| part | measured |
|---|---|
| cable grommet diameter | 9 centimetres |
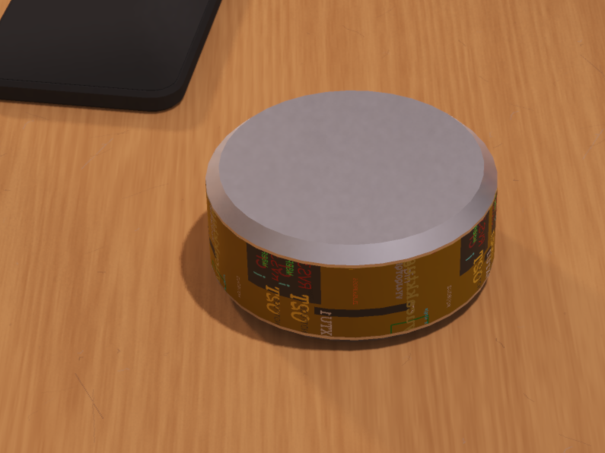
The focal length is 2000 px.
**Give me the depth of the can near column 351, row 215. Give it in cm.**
56

